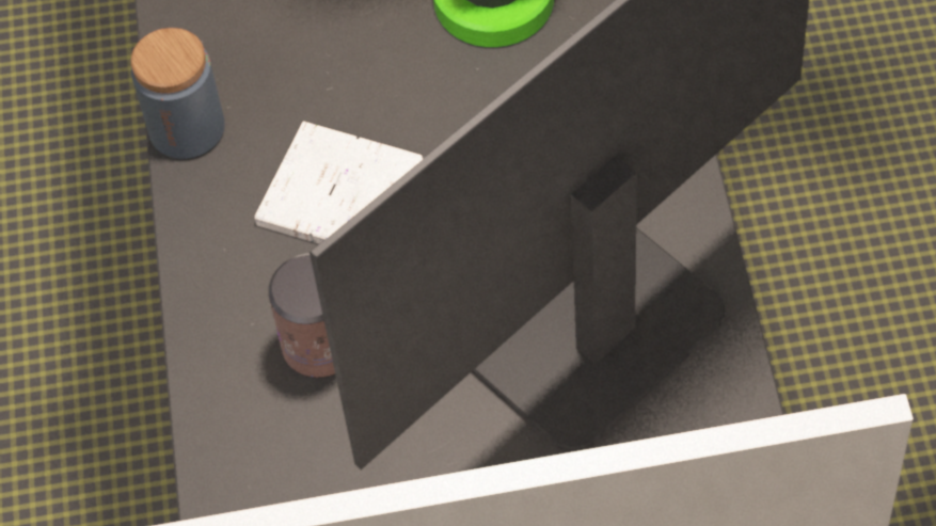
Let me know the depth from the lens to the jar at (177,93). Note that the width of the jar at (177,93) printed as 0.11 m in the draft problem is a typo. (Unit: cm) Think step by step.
Actual span ≈ 7.4 cm
Edge pixels: (140, 103), (215, 82)
Span in the image = √((215 - 140)² + (103 - 82)²) = 78 px
Focal length ≈ 2280 px
Depth = focal length × actual span / span in the image = 2280 × 7.4 / 78 = 216.3 cm
